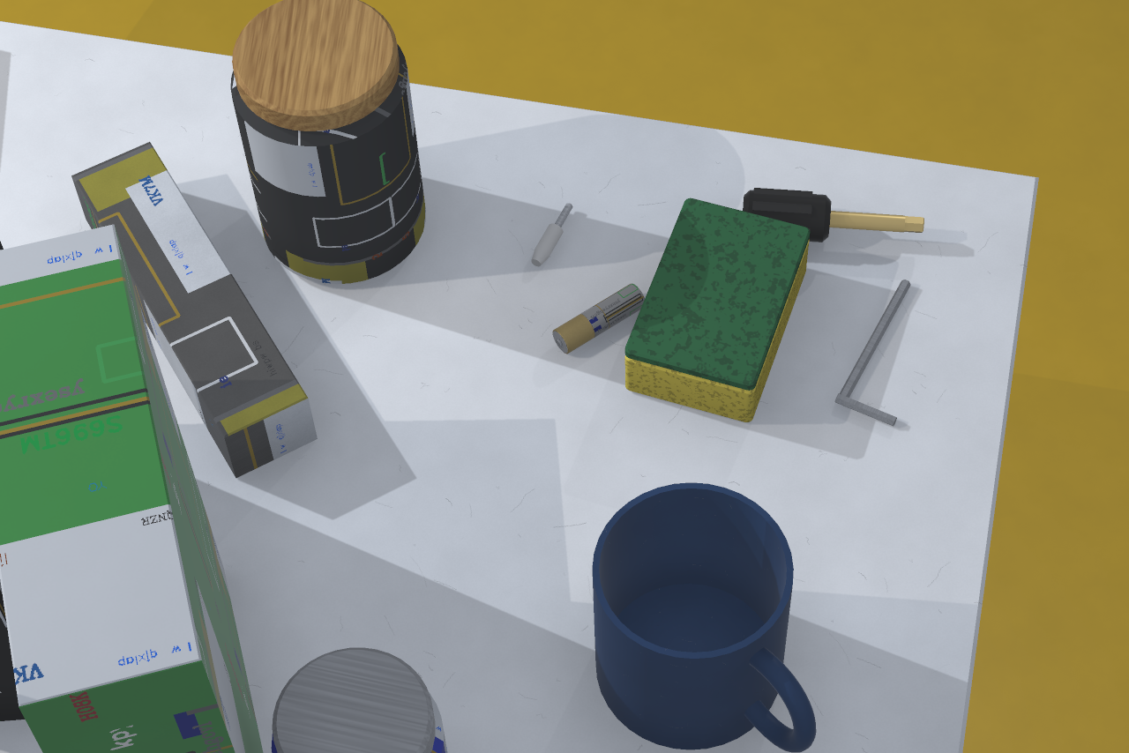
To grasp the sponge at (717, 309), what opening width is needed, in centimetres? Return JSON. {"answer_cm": 7}
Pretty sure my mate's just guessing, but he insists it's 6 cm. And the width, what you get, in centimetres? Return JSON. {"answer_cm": 7}
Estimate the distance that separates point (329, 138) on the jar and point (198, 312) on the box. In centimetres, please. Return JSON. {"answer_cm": 11.7}
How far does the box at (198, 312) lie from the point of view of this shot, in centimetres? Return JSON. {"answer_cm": 110.4}
